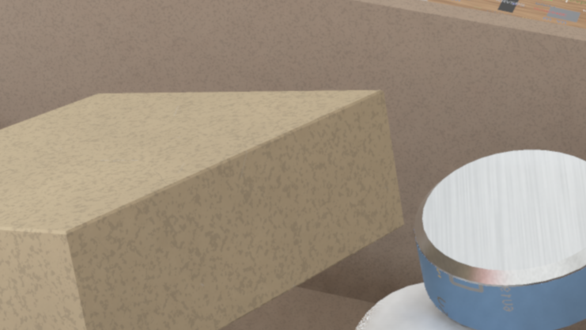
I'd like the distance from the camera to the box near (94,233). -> 493 mm
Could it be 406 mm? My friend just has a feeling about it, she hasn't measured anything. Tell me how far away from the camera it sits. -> 493 mm
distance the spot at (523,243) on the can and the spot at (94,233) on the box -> 200 mm
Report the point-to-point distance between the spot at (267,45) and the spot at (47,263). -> 283 mm
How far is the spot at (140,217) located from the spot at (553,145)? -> 293 mm
